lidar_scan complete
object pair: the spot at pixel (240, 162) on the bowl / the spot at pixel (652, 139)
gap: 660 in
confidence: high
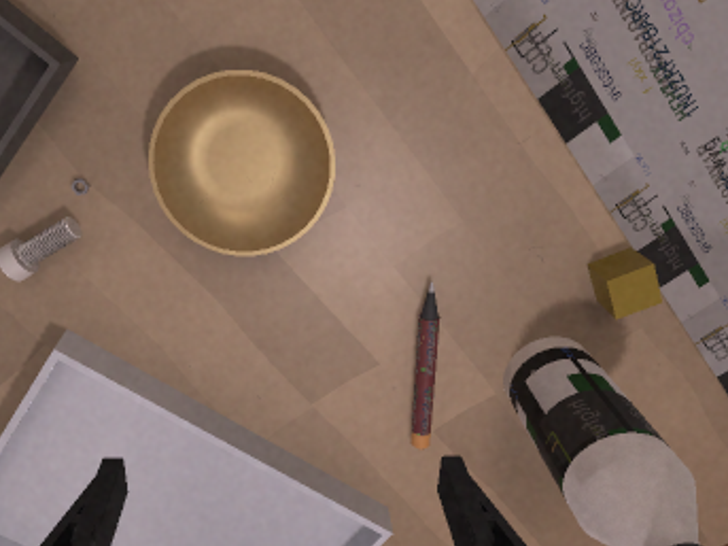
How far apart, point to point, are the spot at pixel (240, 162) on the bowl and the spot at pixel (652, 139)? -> About 39.7 in, going by the photo. Is 660 in a typo?
